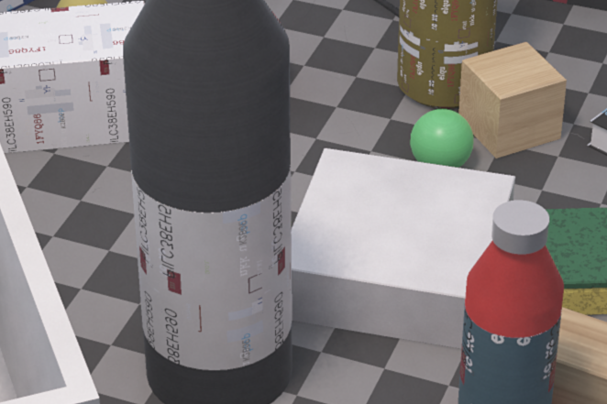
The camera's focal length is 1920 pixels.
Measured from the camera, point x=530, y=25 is 145 centimetres away.
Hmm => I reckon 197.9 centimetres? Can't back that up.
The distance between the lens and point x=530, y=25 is 145 centimetres.
